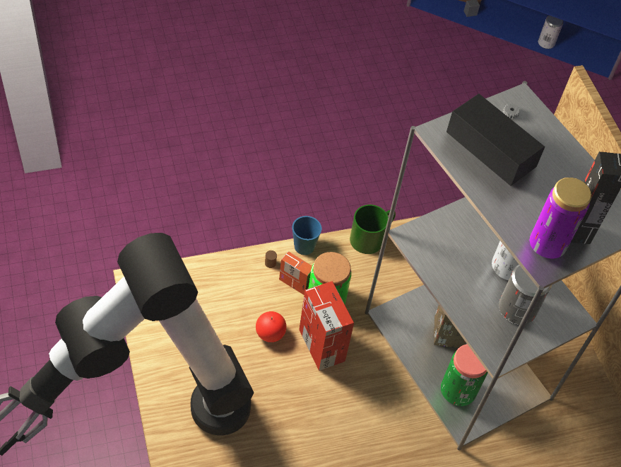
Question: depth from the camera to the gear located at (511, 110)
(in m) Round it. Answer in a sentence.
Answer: I'd estimate 1.8 m.

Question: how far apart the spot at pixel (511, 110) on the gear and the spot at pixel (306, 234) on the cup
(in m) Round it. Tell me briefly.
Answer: approx 0.7 m

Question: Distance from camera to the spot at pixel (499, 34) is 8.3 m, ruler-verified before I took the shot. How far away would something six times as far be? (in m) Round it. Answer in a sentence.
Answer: That would be 49.8 m.

